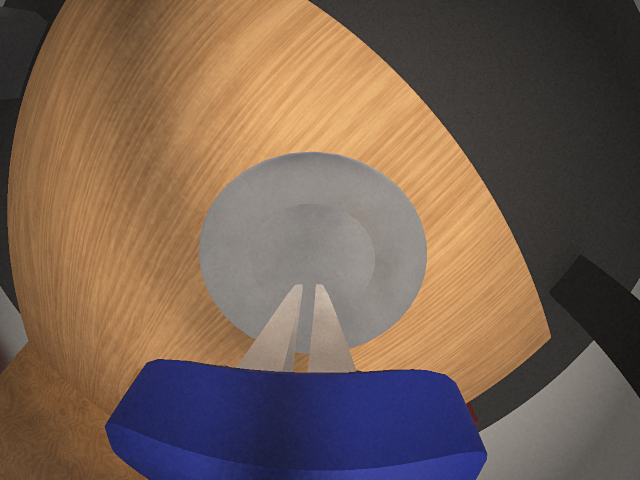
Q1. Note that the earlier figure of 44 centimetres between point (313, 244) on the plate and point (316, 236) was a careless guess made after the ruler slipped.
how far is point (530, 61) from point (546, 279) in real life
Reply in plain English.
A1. The distance from point (546, 279) to point (530, 61) is 155.2 centimetres.

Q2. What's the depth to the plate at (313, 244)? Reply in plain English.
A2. The distance from the camera to the plate at (313, 244) is 20.3 centimetres.

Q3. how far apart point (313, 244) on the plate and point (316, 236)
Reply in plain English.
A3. Between point (313, 244) on the plate and point (316, 236), the distance is 0.7 centimetres.

